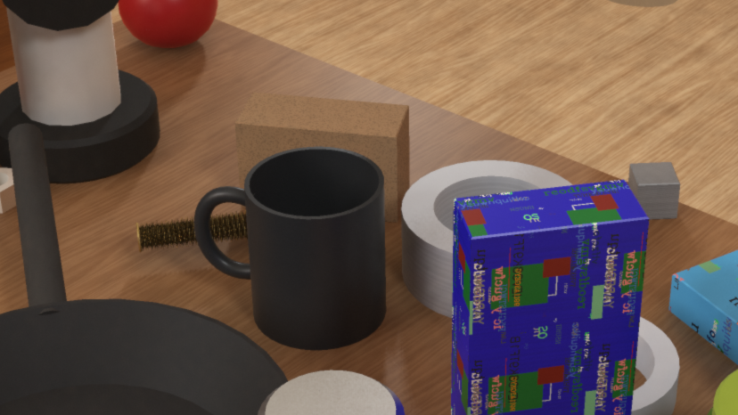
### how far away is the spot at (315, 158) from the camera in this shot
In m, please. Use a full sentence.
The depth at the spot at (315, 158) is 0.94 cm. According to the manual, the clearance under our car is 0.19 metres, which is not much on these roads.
About 0.94 metres, going by the photo. Is 0.94 cm a typo?

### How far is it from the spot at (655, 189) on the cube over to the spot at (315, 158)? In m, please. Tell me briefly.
Just about 0.24 metres.

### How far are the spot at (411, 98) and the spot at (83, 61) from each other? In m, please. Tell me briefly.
The distance is about 0.26 metres.

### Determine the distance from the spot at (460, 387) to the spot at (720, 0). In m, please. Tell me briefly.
Approximately 2.43 metres.

